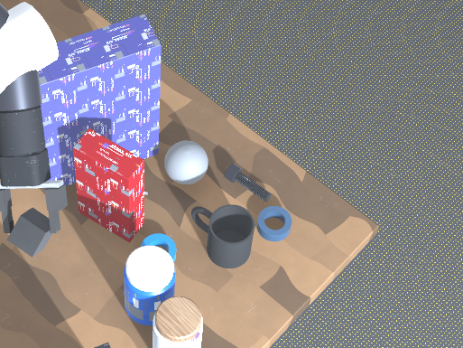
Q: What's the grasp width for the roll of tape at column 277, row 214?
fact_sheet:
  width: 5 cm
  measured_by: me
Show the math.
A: Real size = 5.0 cm, as given
No estimate is needed, so the answer is 5.0 cm.
